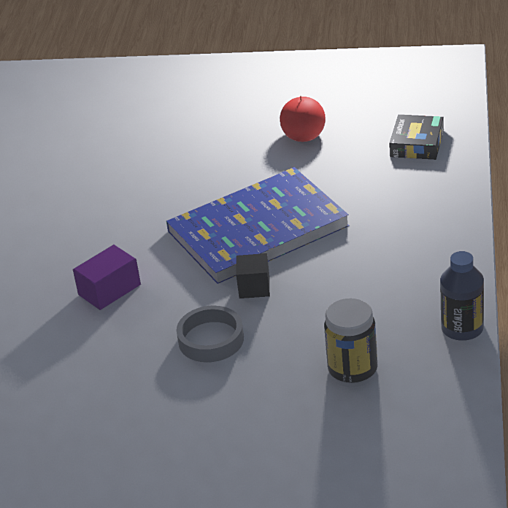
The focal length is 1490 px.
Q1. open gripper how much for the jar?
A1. 7 centimeters.

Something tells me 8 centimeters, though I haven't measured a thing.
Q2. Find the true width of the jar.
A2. 7 centimeters.

